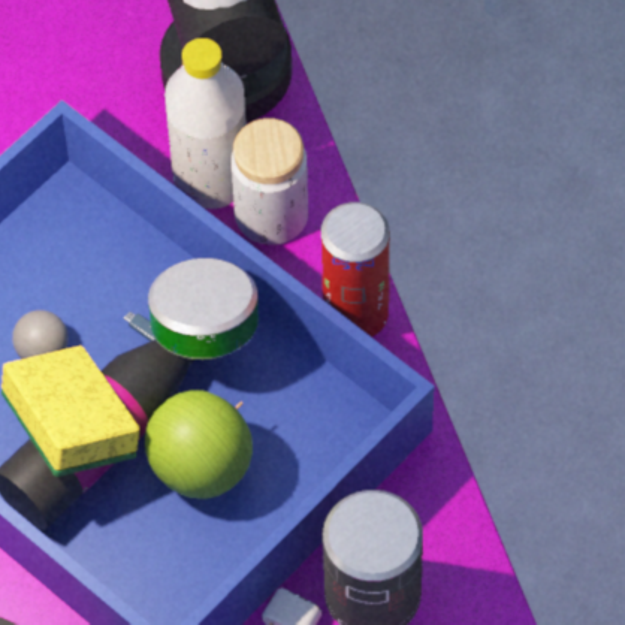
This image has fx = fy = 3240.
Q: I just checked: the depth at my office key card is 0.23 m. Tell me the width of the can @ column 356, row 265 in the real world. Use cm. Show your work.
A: Depth ≈ 251.9 cm
Edge pixels: (322, 269), (389, 269)
Size in pixels = 389 − 322 = 67 px
Actual size = depth × size in pixels ÷ focal length = 251.9 × 67 ÷ 3240 = 5.2 cm
